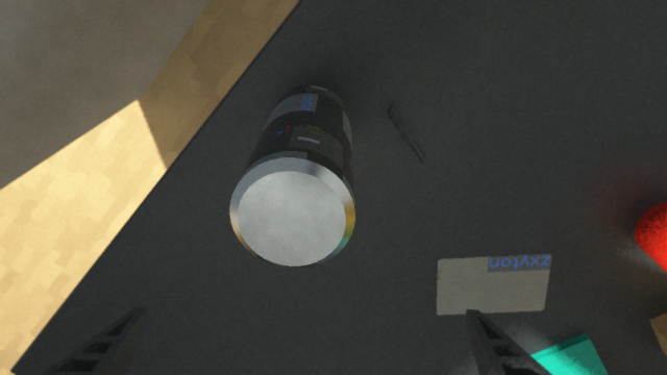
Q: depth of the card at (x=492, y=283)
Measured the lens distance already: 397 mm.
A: 397 mm
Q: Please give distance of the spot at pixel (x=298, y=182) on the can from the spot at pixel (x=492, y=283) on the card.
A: ~258 mm
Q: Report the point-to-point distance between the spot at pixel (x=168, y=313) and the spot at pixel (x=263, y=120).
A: ~201 mm
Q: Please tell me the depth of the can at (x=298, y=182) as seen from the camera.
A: ~203 mm
